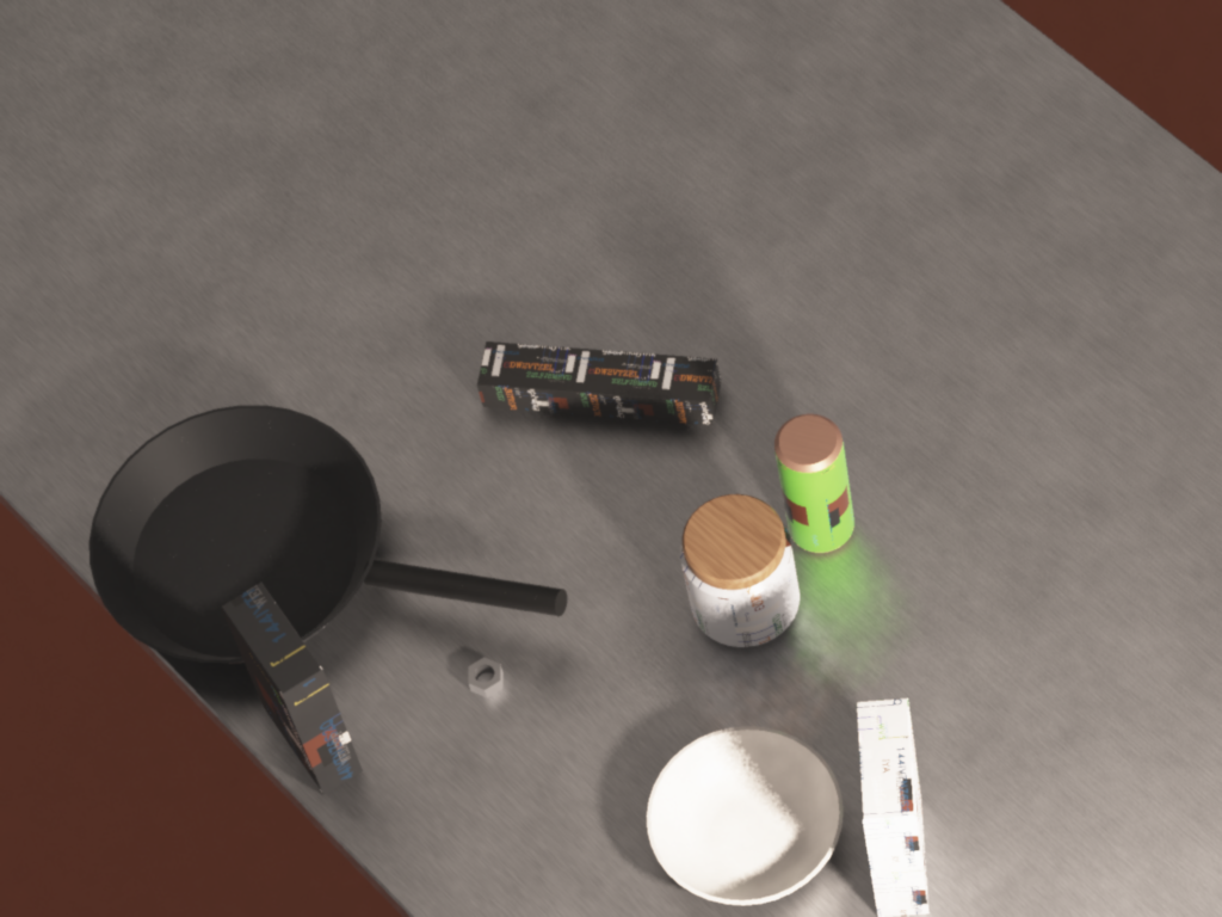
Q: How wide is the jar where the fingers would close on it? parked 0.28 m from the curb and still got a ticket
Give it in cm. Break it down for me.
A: Depth ≈ 310.4 cm
Edges: (685, 579), (792, 561)
Apparent size = √((792 − 685)² + (579 − 561)²) = 109 px
Focal length ≈ 4010 px
Real size = depth × apparent size / focal length = 310.4 × 109 / 4010 = 8.4 cm
